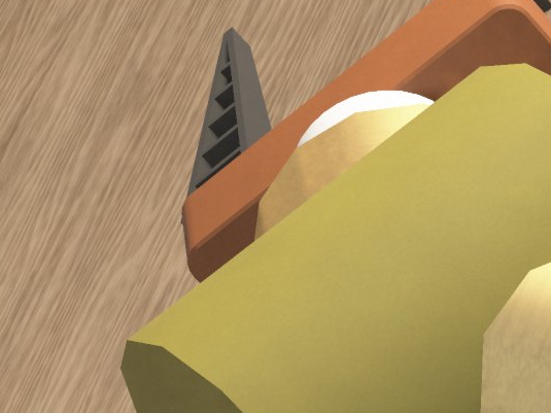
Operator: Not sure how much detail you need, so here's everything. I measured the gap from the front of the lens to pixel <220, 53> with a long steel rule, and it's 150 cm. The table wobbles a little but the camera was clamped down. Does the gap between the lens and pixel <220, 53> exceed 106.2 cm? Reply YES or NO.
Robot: YES
